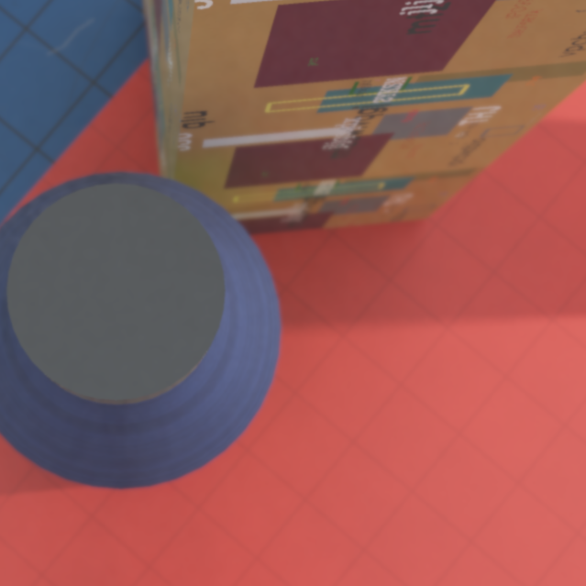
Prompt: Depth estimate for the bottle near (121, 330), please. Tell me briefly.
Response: The depth of the bottle near (121, 330) is 0.177 m.

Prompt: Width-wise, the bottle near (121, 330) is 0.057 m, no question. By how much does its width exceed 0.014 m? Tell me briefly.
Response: That comes to 0.043 m.

